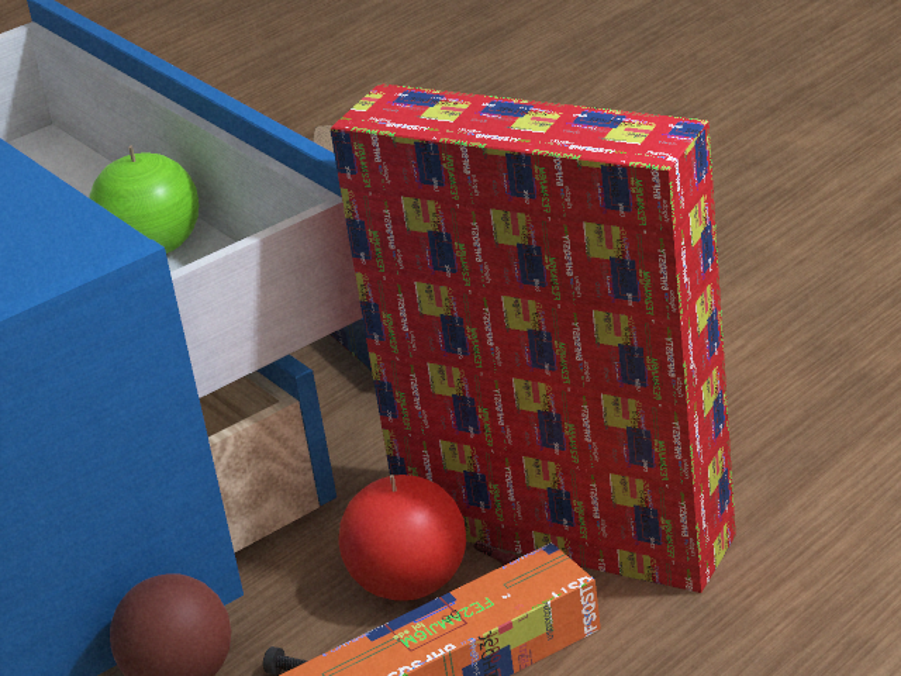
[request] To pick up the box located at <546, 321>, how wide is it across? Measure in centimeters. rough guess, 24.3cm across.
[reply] Roughly 20.4cm.
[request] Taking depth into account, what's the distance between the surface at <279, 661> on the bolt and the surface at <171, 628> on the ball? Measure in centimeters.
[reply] Roughly 7.1cm.
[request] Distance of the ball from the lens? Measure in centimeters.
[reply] Roughly 112.7cm.
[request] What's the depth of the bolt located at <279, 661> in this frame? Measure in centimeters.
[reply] Roughly 116.4cm.
